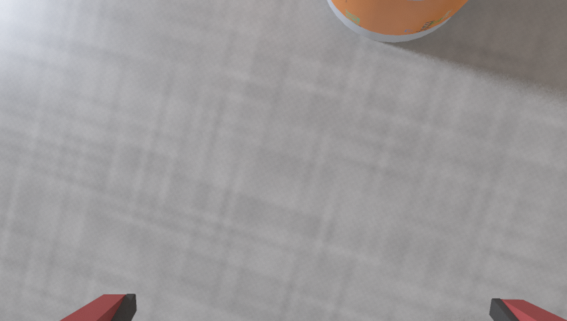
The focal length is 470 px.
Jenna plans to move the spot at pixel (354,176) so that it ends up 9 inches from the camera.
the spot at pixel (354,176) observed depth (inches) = 7
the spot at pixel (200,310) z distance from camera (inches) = 8
